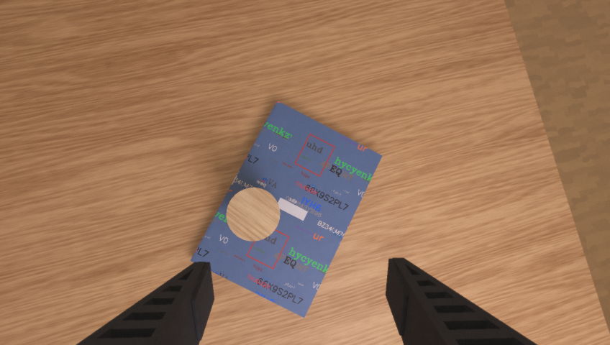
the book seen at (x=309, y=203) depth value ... 38.1 centimeters
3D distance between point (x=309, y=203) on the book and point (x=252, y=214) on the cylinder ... 9.8 centimeters
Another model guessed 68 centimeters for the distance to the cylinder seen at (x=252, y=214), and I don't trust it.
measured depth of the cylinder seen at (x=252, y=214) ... 29.7 centimeters
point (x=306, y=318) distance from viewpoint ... 38.3 centimeters
